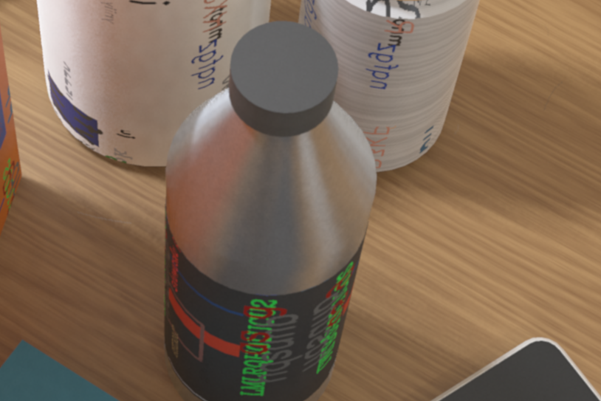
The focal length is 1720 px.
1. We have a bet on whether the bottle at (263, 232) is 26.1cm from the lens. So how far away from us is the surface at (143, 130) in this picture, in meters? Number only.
0.652
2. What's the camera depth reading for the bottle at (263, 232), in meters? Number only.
0.505
